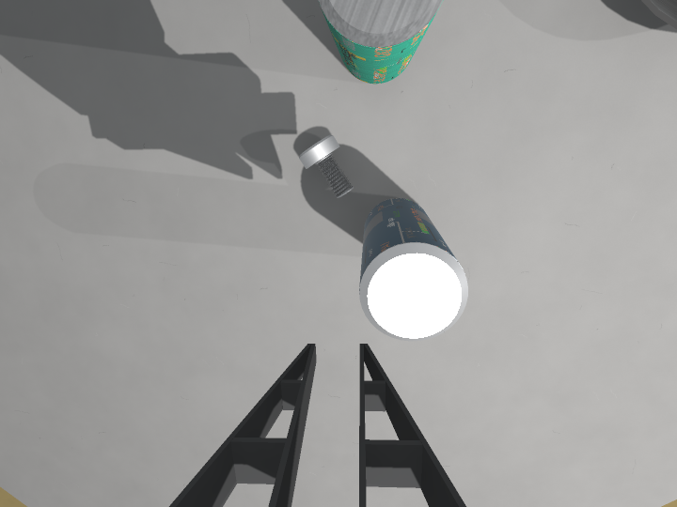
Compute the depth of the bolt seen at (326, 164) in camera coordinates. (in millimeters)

approx. 279mm

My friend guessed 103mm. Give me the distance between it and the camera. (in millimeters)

approx. 279mm

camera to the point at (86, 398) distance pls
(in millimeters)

approx. 392mm

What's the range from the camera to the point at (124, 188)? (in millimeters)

approx. 318mm

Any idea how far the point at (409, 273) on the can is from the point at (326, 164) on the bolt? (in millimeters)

approx. 132mm

